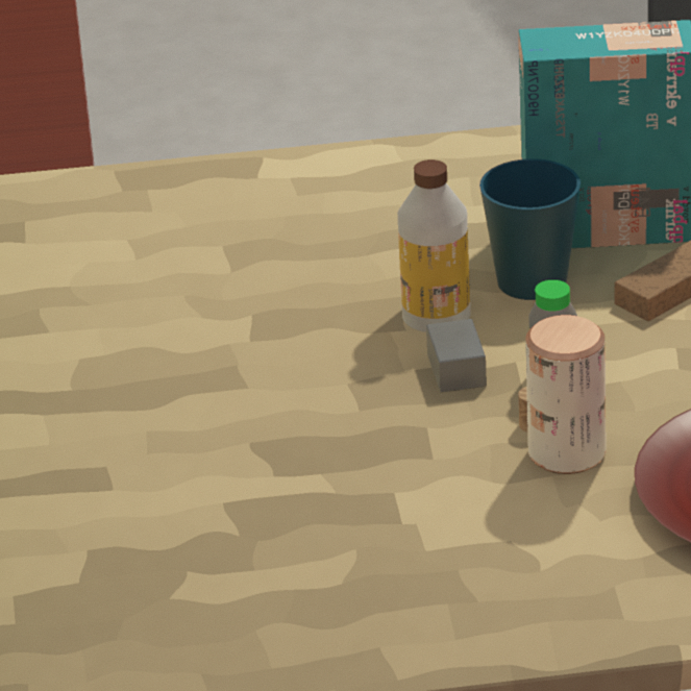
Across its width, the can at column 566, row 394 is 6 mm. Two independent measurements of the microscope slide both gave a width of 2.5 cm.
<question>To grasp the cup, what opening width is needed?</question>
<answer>That'd be about 8 cm.</answer>
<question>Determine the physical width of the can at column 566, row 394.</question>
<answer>Roughly 6 cm. The 6 mm figure must have the wrong number or unit.</answer>
